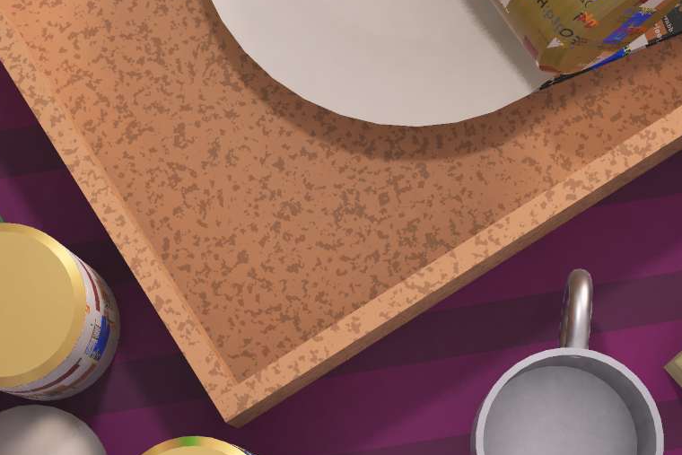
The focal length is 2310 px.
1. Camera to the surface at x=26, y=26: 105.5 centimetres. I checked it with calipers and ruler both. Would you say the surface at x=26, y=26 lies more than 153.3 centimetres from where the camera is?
no
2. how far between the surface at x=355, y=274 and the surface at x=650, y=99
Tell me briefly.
15.5 centimetres
